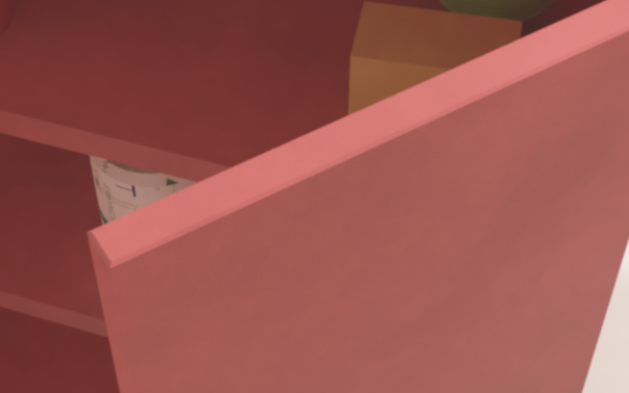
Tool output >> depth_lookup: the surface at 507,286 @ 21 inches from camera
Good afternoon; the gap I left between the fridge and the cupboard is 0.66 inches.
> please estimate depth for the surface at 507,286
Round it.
21 inches
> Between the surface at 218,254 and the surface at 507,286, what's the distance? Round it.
approx. 7 inches
